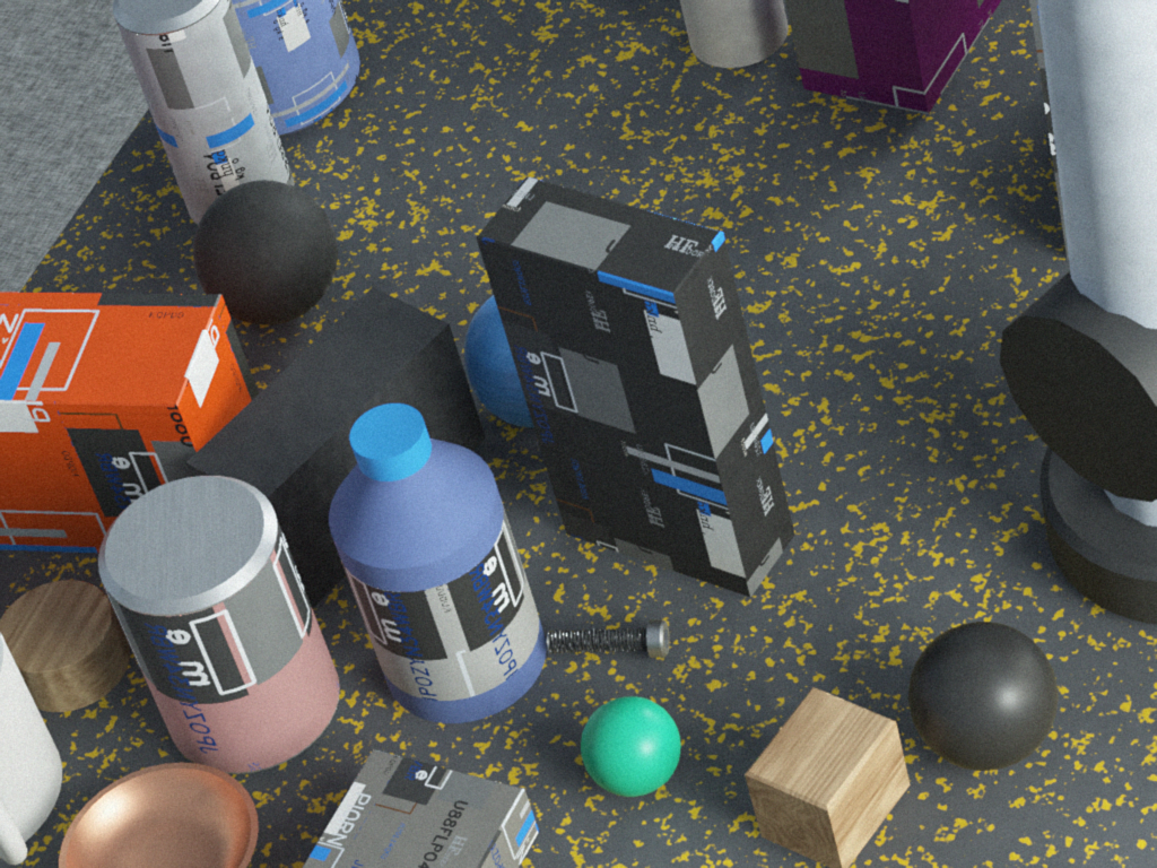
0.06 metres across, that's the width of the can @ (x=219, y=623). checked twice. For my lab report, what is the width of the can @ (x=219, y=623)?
0.06 metres.

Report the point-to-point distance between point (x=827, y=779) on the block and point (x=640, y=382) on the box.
0.15 metres.

